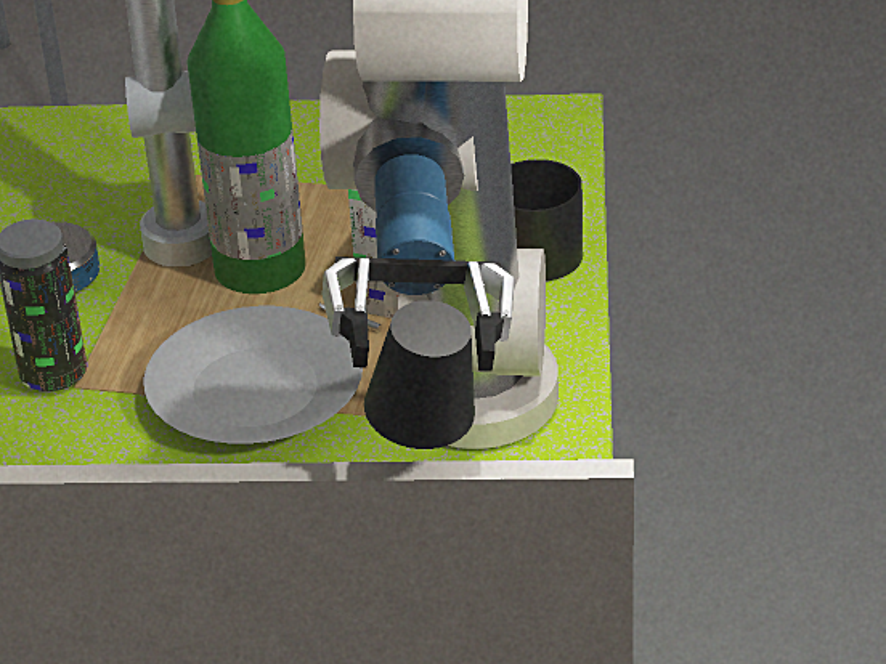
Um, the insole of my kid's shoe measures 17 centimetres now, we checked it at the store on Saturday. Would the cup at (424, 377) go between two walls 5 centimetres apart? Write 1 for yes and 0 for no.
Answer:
0
